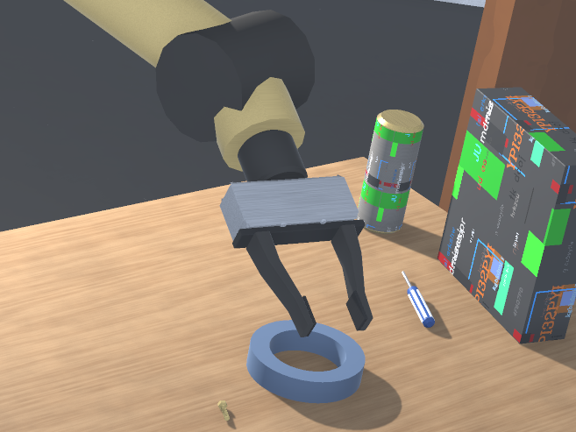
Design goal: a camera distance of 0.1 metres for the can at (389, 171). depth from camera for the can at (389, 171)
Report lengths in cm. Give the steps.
Actual span: about 14.0 cm
Opposite edges: (377, 232), (402, 110)
Span in pixels = sqrt((402 - 377)^2 + (232 - 110)^2) = 125 px
Focal length: about 2000 px
Depth = focal length * actual span / span in pixels = 2000 * 14.0 / 125 = 224.0 cm
